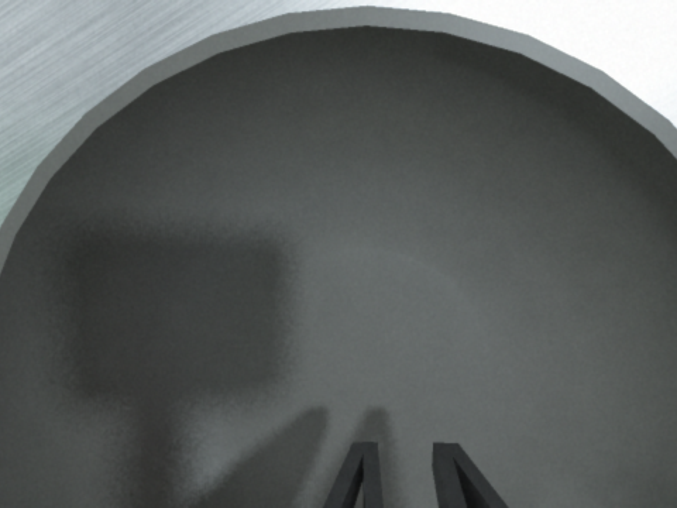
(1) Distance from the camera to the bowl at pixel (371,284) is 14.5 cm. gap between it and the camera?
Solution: It's 14.5 cm away.
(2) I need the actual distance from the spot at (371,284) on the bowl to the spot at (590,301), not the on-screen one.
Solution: 4.5 cm
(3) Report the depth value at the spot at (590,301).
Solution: The depth is 13.5 cm.
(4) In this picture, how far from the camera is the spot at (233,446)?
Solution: 15.4 cm.
